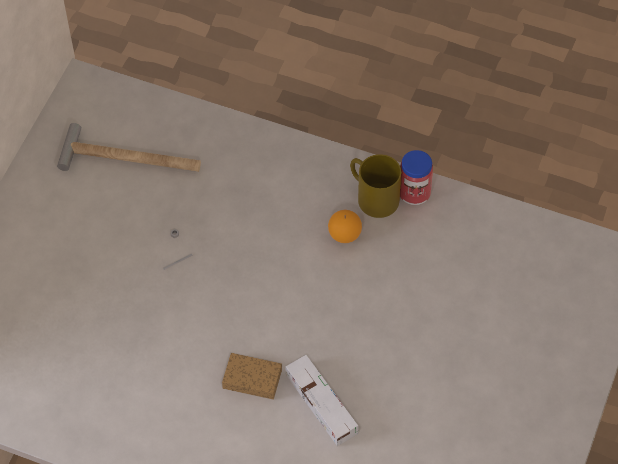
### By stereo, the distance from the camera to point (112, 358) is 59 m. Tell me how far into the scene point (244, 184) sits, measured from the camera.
Close to 3.75 m.

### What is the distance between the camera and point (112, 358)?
About 3.53 m, going by the photo. Is 59 m a typo?

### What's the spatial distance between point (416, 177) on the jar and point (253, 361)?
The distance is about 0.52 m.

